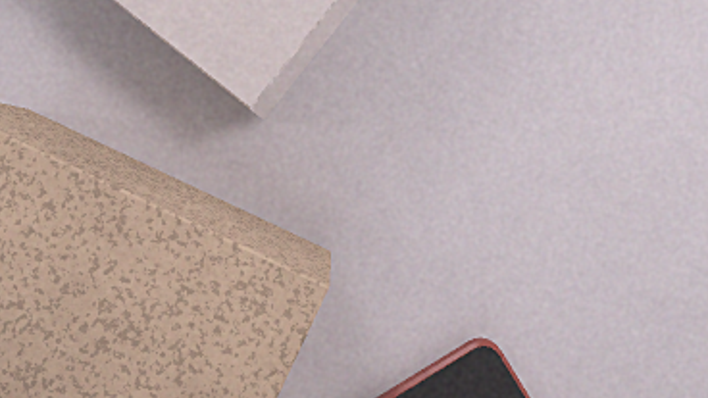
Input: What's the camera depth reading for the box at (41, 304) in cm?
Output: Around 18.2 cm.
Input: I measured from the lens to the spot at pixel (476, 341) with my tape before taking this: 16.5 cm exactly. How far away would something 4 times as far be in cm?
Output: 66 cm.
